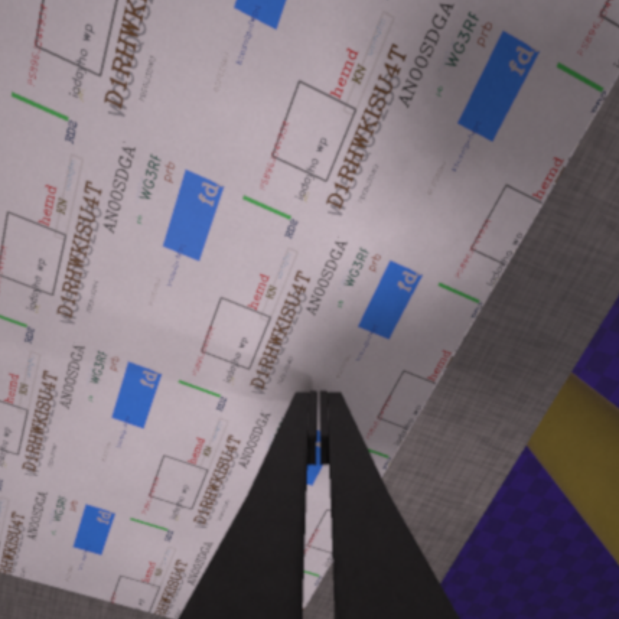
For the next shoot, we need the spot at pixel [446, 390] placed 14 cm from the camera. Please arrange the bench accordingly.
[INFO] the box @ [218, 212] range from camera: 10 cm.
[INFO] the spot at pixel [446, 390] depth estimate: 18 cm.
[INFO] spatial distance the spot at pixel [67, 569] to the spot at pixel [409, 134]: 17 cm.
